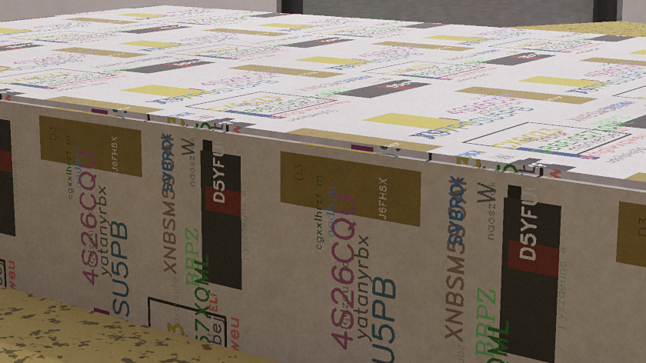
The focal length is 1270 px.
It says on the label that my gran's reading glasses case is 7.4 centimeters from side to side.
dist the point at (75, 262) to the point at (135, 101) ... 2.9 centimeters
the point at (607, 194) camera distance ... 15.1 centimeters
